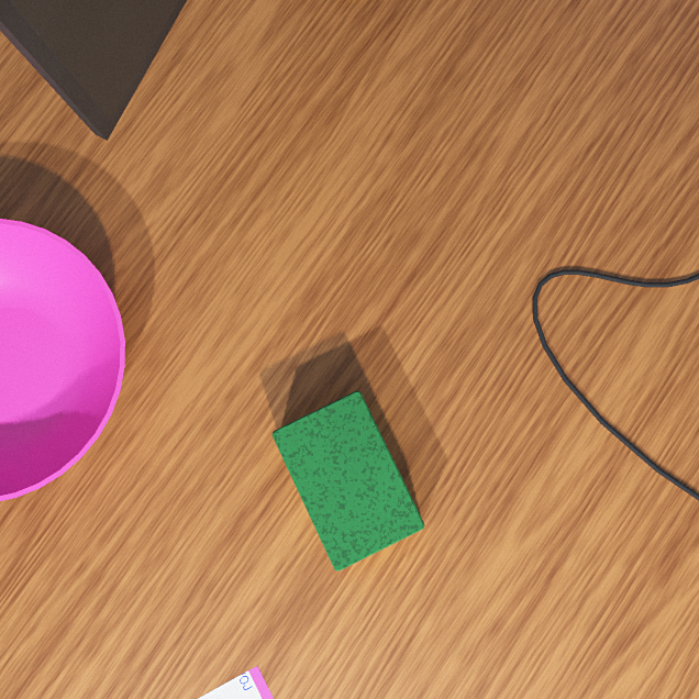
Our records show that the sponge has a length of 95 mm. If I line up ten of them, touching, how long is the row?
950 mm
